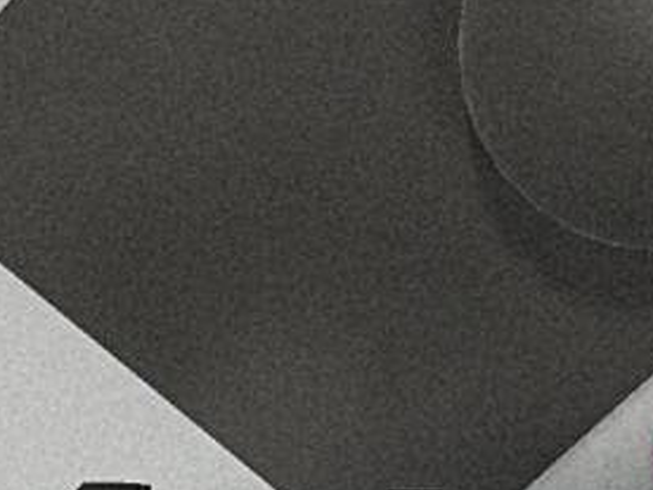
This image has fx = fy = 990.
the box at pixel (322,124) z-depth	16.5 centimetres
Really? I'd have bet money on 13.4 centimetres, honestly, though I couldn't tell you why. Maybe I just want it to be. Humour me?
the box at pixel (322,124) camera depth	16.5 centimetres
